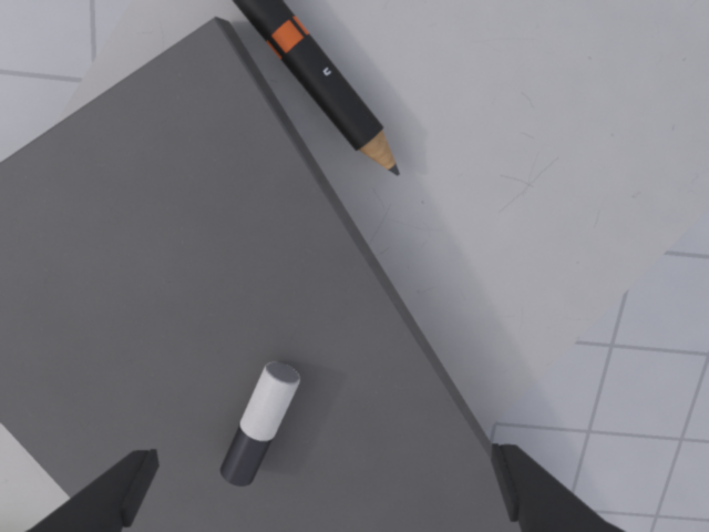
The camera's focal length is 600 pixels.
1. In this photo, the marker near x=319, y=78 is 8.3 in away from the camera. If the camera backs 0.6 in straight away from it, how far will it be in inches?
8.9 in
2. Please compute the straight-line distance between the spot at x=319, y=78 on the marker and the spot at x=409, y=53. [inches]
about 1.4 in
